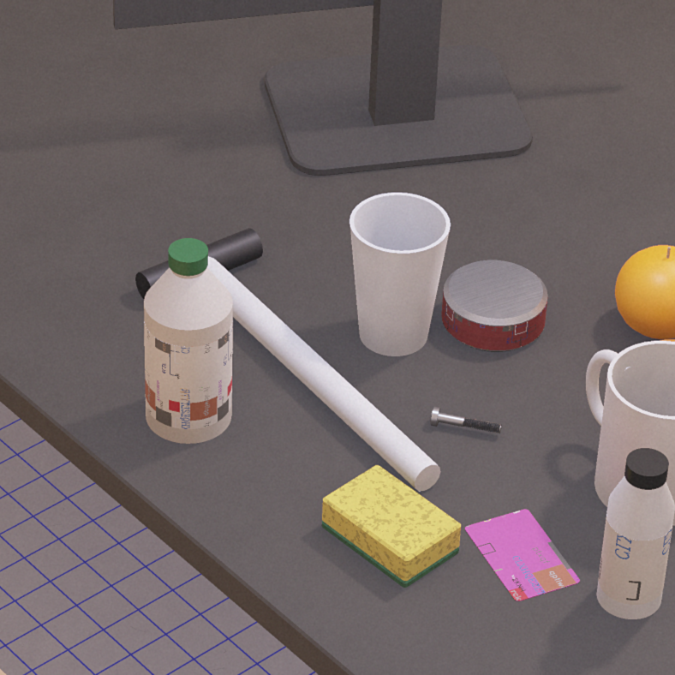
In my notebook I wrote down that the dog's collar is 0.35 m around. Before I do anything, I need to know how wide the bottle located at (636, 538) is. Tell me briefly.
Somewhere near 0.05 m.
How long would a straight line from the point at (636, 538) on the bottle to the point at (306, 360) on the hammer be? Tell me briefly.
0.35 m
